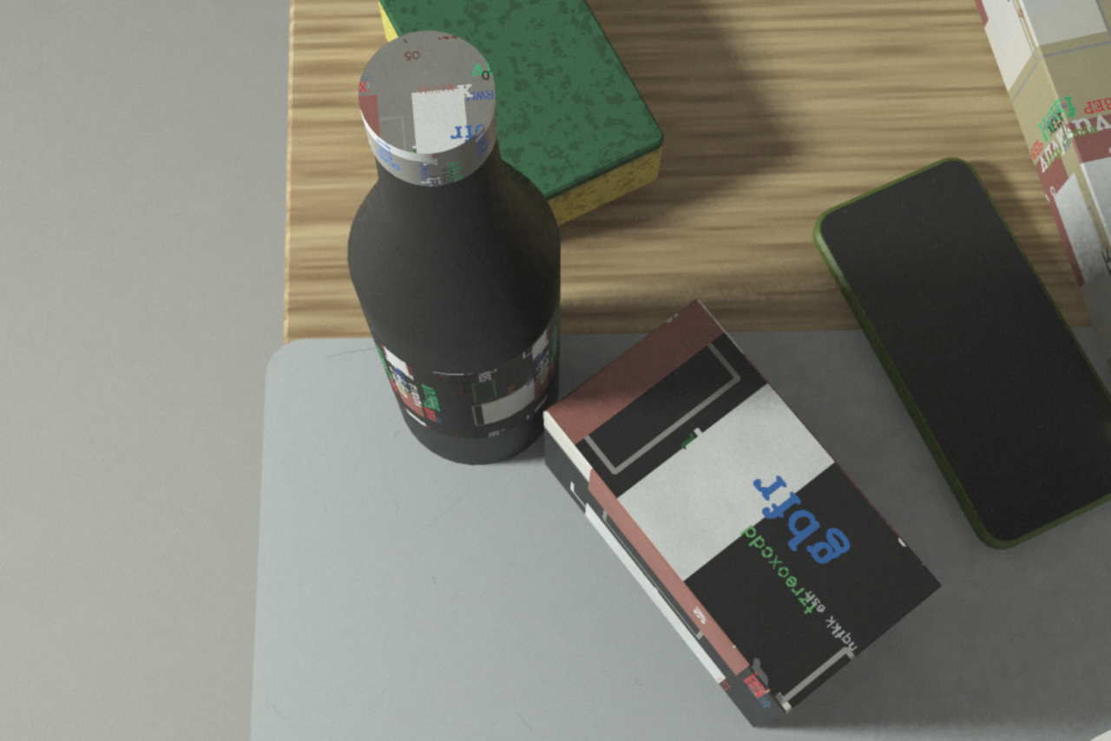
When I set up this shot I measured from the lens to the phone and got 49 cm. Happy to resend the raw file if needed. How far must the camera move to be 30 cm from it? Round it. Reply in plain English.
Going by the figure you gave, it's 19 cm.

